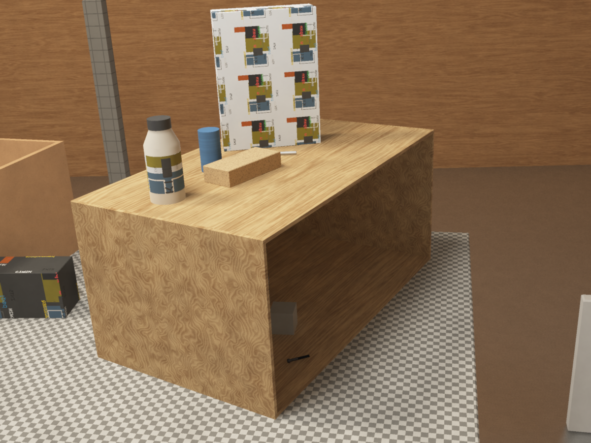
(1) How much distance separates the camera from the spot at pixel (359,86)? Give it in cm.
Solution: 393.8
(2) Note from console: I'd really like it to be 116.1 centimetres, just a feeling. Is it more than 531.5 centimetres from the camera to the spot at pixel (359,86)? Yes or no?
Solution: no
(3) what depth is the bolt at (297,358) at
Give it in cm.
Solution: 98.1
